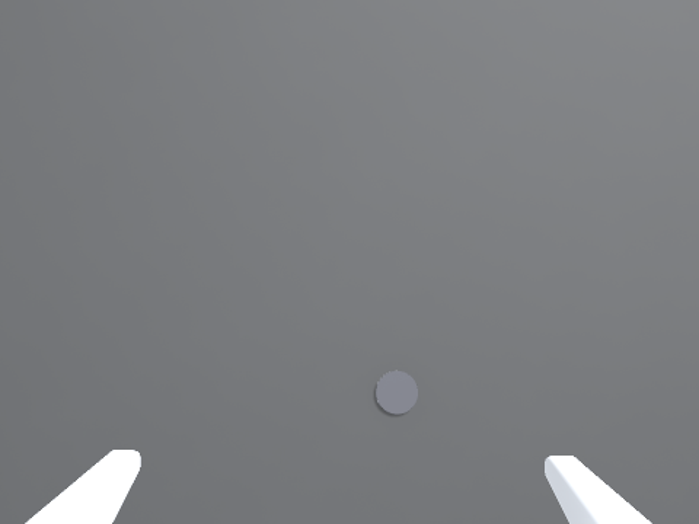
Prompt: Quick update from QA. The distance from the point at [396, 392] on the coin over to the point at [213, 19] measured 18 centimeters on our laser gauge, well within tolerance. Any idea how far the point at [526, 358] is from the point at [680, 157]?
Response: 11.9 centimeters

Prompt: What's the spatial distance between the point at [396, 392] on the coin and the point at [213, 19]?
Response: 18 centimeters

